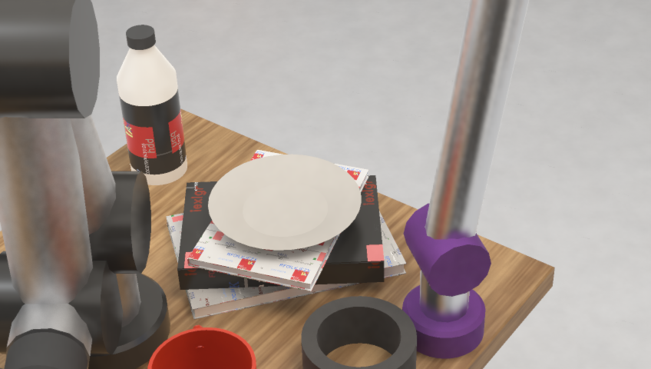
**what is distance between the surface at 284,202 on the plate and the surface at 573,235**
45.6 in

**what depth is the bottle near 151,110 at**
49.8 in

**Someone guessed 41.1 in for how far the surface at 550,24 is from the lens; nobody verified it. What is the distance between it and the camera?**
112.7 in

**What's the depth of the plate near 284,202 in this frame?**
47.5 in

